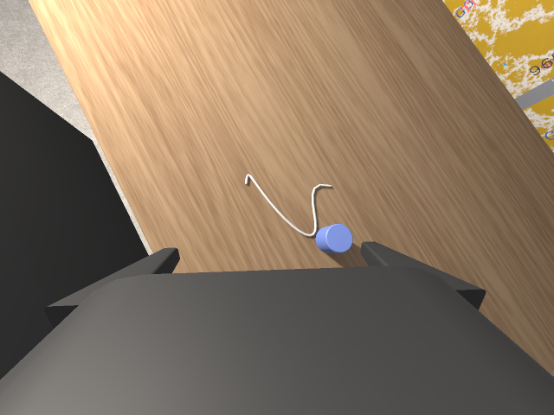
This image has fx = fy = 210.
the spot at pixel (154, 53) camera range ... 379 millimetres.
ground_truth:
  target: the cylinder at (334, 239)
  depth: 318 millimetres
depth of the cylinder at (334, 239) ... 318 millimetres.
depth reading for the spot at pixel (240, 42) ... 415 millimetres.
